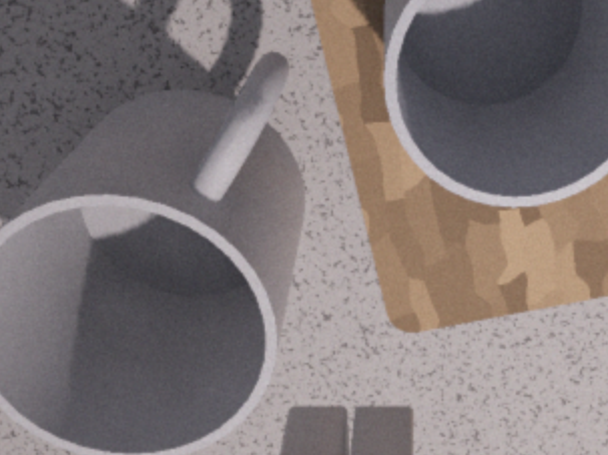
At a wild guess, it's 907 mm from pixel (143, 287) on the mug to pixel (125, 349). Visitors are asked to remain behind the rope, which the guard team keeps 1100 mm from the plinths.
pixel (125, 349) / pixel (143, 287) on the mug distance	40 mm.
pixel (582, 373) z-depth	363 mm.
